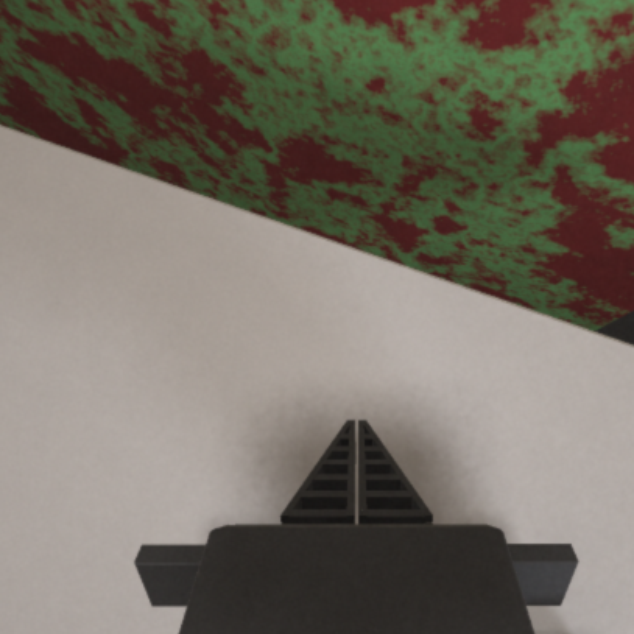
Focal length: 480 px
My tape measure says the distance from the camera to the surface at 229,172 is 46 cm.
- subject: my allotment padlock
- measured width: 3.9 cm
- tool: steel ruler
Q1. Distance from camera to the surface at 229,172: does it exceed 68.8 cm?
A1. Nope

